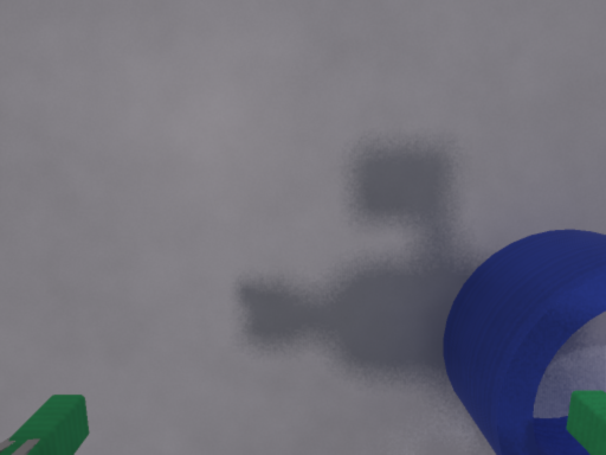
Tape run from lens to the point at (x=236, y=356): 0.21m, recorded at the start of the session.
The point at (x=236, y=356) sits 0.21m from the camera.
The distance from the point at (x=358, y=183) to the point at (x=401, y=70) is 0.06m.
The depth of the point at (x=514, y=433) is 0.15m.
